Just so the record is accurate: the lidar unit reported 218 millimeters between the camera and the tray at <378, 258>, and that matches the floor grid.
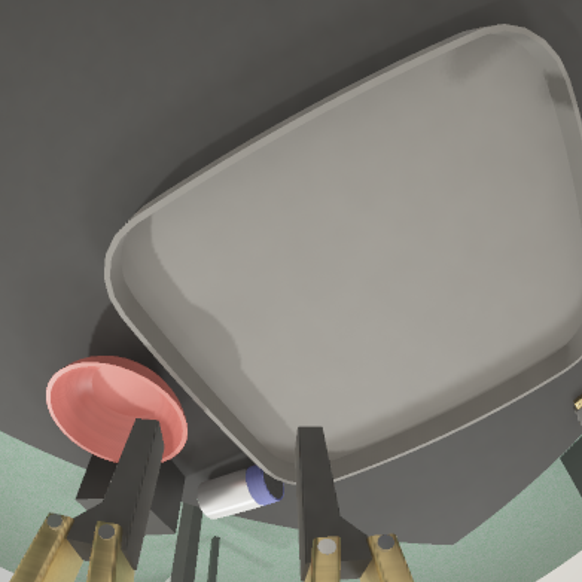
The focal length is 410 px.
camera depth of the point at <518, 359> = 263 millimeters
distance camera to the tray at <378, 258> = 218 millimeters
